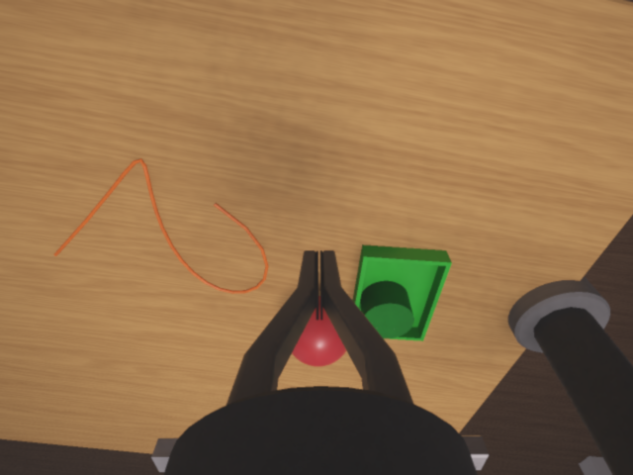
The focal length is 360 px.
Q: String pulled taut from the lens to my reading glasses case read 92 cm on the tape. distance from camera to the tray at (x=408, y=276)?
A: 34.6 cm
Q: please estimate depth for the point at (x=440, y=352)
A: 41.5 cm
